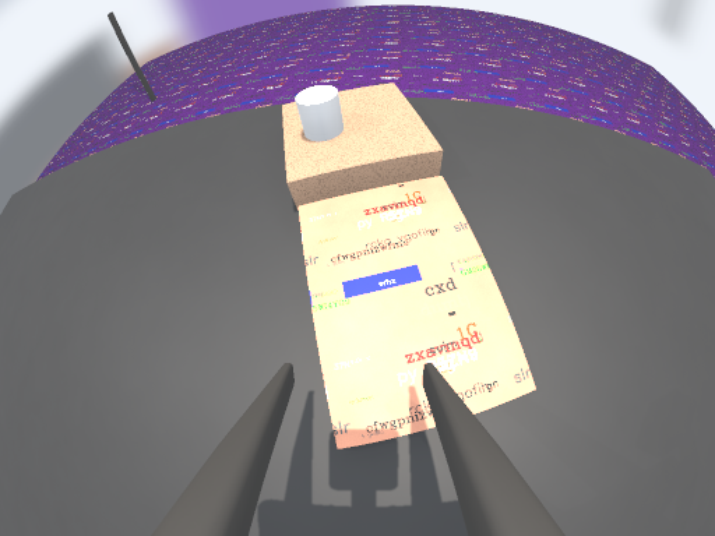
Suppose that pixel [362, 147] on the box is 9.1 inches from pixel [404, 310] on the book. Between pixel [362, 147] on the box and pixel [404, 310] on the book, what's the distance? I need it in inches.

9.1

